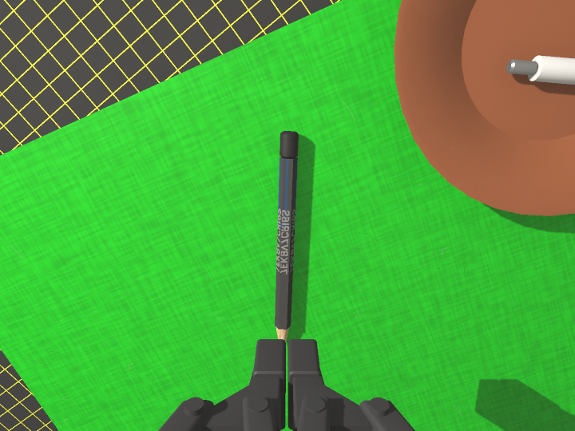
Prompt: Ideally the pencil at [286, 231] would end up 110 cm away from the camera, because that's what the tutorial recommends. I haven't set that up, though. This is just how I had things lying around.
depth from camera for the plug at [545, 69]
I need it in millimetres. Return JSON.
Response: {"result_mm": 163}

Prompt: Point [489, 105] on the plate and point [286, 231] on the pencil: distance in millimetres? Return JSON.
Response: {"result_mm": 105}

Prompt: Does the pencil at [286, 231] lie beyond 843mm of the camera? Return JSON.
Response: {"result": false}

